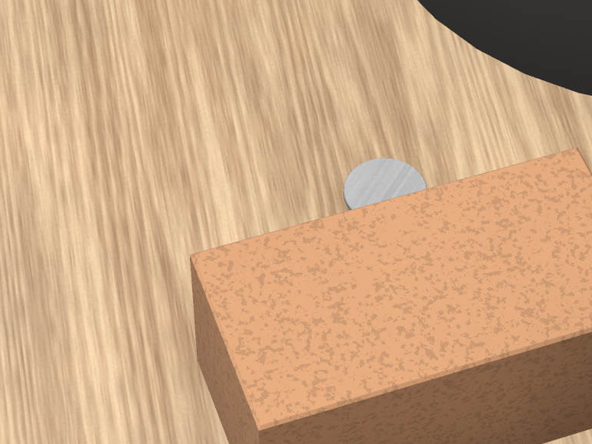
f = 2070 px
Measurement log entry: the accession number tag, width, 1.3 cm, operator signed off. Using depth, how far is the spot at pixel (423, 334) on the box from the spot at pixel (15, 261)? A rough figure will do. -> approximately 13 cm
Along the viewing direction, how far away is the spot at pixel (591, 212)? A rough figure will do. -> approximately 52 cm
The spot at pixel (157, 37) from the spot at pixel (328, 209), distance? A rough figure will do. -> approximately 8 cm
